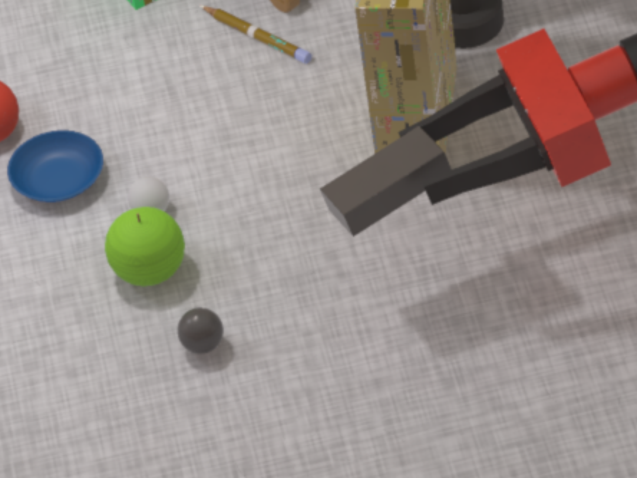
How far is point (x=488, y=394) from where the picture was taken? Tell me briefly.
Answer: Roughly 9.9 ft from the viewpoint.
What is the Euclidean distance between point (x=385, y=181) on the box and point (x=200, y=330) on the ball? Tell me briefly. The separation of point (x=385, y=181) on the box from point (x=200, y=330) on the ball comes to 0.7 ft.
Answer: No need to estimate: it's 0.7 ft.
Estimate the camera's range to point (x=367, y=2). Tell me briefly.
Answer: Depth: 9.7 ft.
